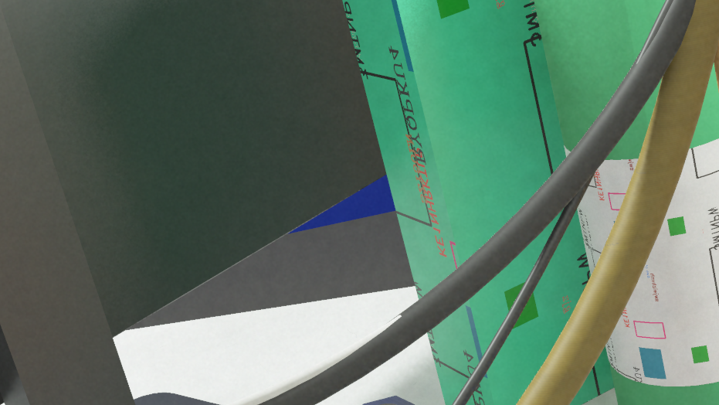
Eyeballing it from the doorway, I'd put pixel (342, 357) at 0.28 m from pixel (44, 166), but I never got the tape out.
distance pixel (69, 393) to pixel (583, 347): 0.38 m
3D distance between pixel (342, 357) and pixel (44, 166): 0.349 m
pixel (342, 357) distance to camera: 0.377 m
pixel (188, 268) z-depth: 0.788 m
